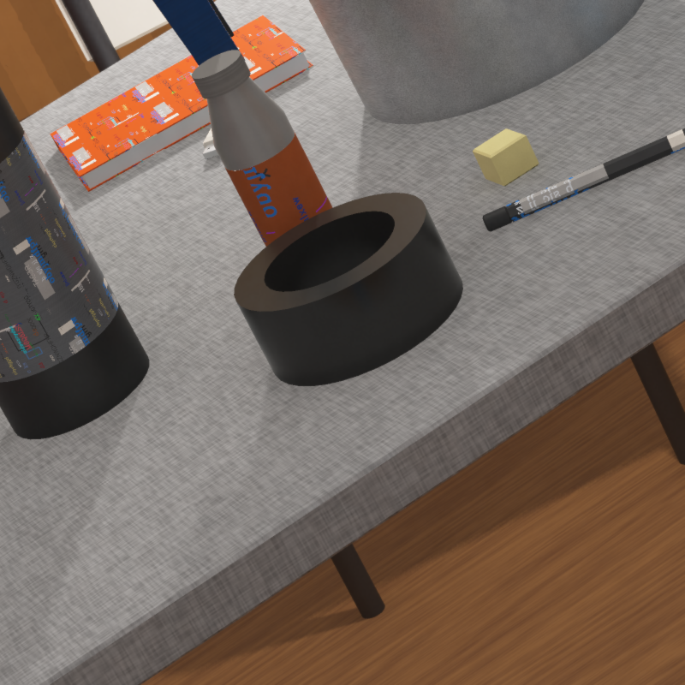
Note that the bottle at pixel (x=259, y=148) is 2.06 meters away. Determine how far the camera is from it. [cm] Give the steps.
Depth ≈ 206.0 cm (as stated)
No estimate is needed, so the answer is 206.0 cm.
